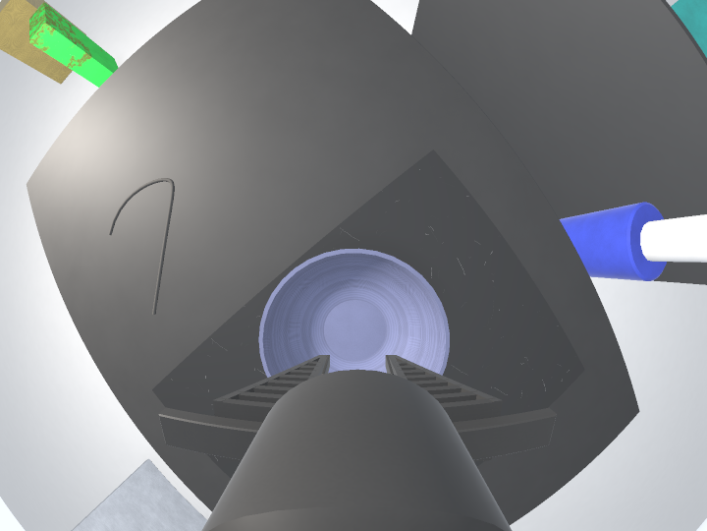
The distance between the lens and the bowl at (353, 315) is 26.6 cm.
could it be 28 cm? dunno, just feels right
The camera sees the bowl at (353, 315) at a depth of 26.6 cm.
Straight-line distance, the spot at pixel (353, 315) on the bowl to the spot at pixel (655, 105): 50.4 cm.
